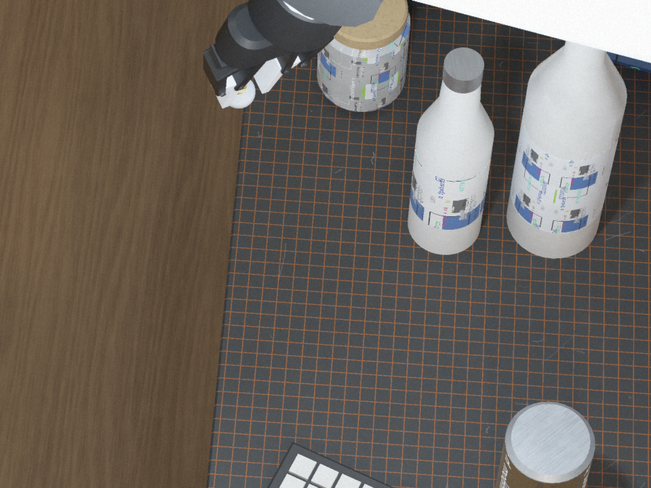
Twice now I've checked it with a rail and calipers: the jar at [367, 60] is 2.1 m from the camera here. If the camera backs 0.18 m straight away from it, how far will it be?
It works out to 2.28 m.

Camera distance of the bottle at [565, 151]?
It's 1.96 m away.

